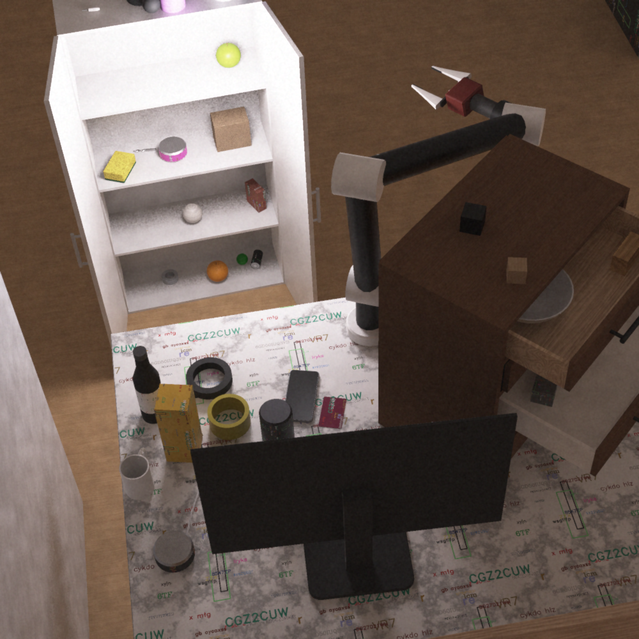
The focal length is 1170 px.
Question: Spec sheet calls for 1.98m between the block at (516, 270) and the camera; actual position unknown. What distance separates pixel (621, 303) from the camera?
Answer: 2.21m

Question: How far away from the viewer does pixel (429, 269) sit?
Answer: 2.26m

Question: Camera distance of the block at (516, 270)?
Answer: 2.2m

